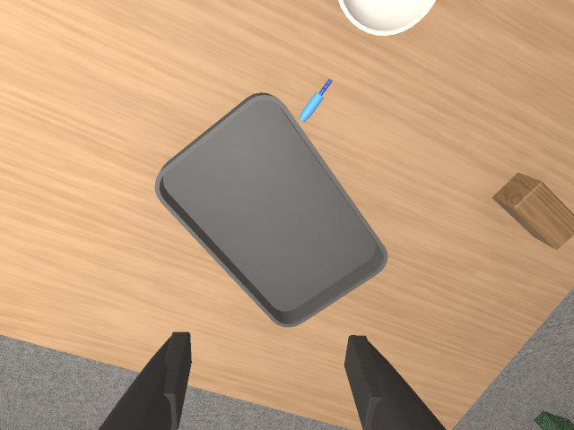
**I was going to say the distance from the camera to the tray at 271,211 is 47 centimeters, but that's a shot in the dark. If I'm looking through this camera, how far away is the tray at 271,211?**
approx. 33.9 centimeters

